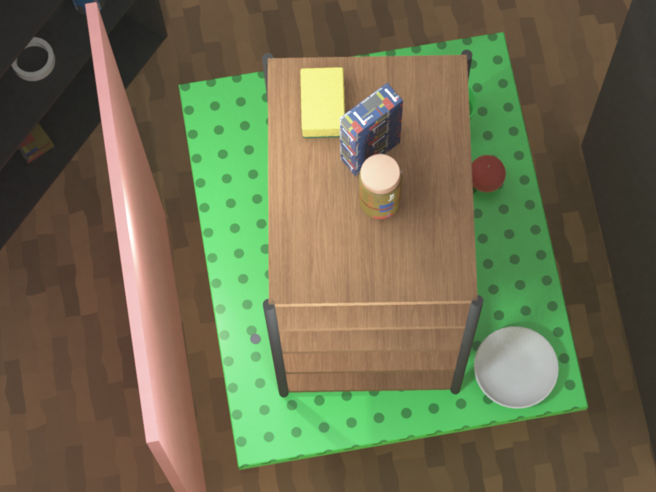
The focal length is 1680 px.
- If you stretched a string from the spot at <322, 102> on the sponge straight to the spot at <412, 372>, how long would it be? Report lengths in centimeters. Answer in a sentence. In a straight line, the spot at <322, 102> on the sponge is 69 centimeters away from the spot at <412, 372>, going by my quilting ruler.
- In the real scene, the spot at <322, 102> on the sponge and the spot at <412, 372> are separated by 69 centimeters, point to point.
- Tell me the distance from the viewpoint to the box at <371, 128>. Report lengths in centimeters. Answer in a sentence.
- The z-distance from the camera to the box at <371, 128> is 246 centimeters.
